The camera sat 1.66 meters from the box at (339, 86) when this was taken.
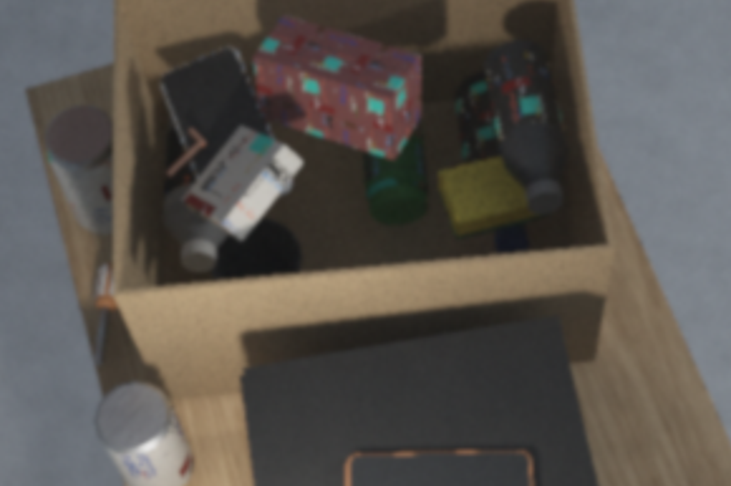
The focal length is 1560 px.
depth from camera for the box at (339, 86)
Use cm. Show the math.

Depth ≈ 166.0 cm (from the question)
No estimate is needed, so the answer is 166.0 cm.
